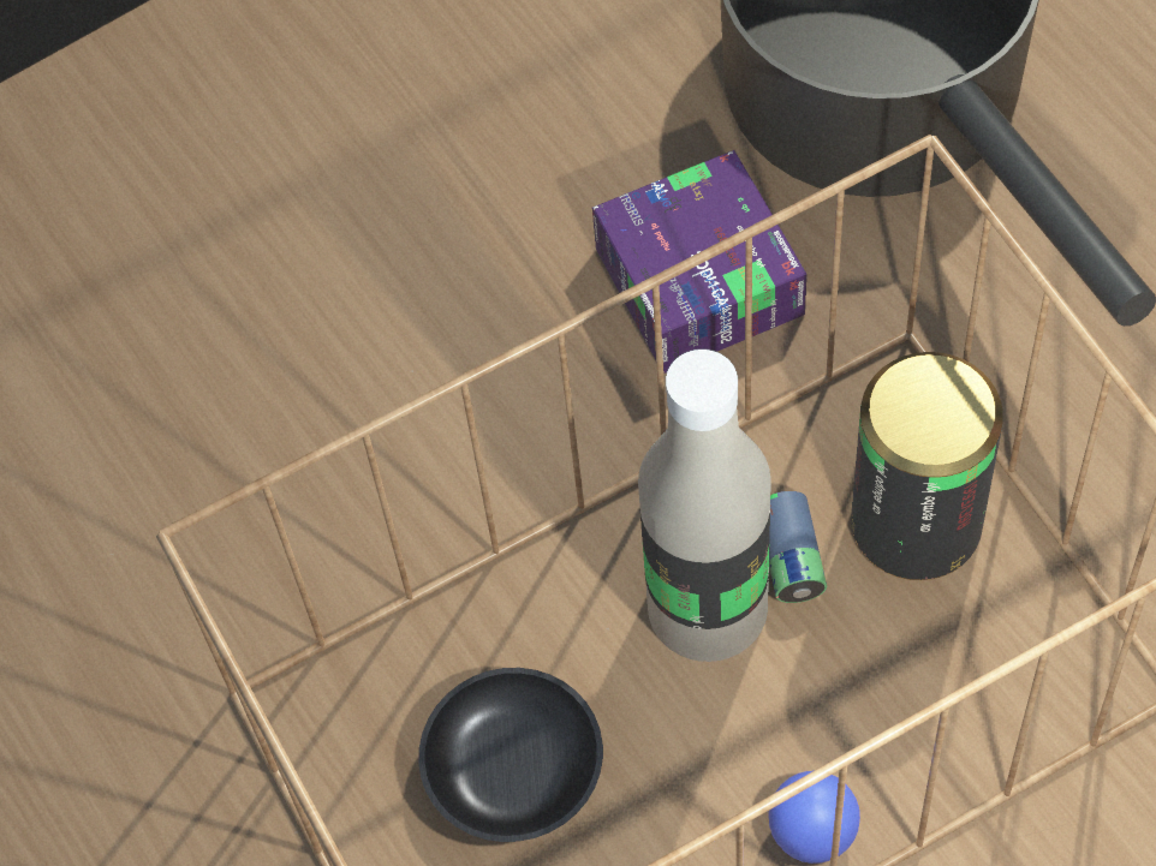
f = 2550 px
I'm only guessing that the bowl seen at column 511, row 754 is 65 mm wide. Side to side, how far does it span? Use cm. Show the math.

Distance from the camera ~ 122.1 cm
Edges: (418, 754), (602, 754)
Apparent size = 602 - 418 = 184 px
Physical size = distance from the camera * apparent size / focal length = 122.1 * 184 / 2550 = 8.8 cm
